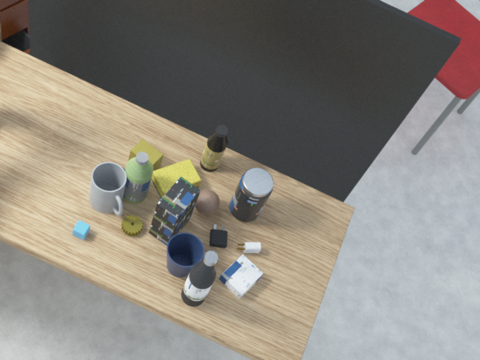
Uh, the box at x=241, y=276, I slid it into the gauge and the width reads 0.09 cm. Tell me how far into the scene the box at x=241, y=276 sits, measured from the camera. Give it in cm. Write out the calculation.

0.09 cm can't be right, so I'll go by the picture.
Physical span: about 9.0 cm
Opposite edges: (228, 288), (253, 263)
Apparent span = sqrt((253 - 228)^2 + (288 - 263)^2) = 35 px
Focal length: about 740 px
Depth = focal length * physical span / apparent span = 740 * 9.0 / 35 = 190.3 cm
